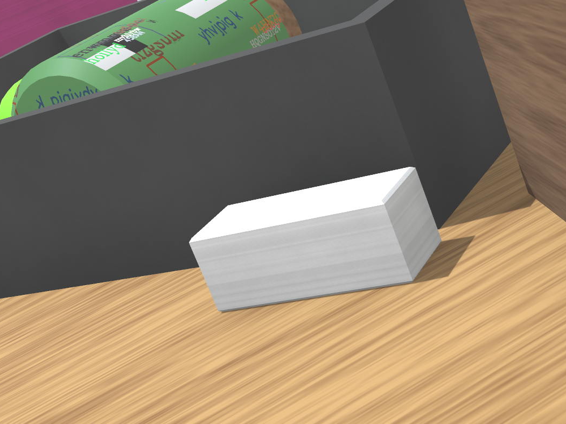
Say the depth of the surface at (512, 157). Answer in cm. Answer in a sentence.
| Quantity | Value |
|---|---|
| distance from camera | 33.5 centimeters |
The scene depth at the surface at (512, 157) is 33.5 cm.
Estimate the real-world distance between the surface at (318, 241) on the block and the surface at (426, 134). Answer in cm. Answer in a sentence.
The distance from the surface at (318, 241) on the block to the surface at (426, 134) is 4.5 cm.
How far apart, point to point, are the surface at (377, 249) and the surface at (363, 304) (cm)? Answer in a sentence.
The straight-line distance between the surface at (377, 249) and the surface at (363, 304) is 1.3 cm.
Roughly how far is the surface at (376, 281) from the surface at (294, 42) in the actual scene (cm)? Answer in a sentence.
Between the surface at (376, 281) and the surface at (294, 42), the distance is 6.5 cm.
